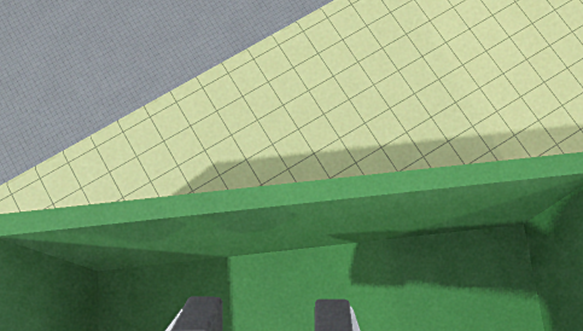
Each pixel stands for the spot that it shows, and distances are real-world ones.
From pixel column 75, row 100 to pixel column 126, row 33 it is 16cm.
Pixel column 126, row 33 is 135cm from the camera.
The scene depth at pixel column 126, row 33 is 135cm.
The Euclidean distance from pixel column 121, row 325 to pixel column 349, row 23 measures 13cm.
